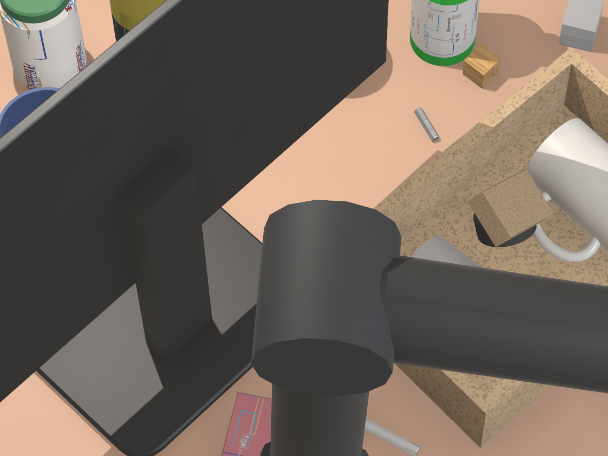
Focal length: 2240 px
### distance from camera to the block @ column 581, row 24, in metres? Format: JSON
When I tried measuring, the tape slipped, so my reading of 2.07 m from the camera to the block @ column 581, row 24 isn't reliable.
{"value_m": 2.03}

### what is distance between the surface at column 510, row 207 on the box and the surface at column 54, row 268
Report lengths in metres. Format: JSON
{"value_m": 0.41}

